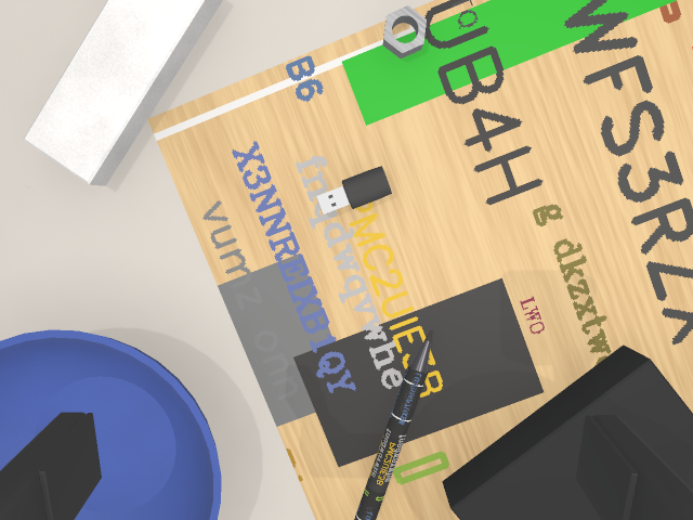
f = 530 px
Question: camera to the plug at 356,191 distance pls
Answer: The camera is 21.2 cm from the plug at 356,191.

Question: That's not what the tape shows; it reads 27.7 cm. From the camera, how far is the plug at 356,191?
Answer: The depth is 27.7 cm.

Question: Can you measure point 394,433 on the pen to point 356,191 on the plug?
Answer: I get 13.6 cm.

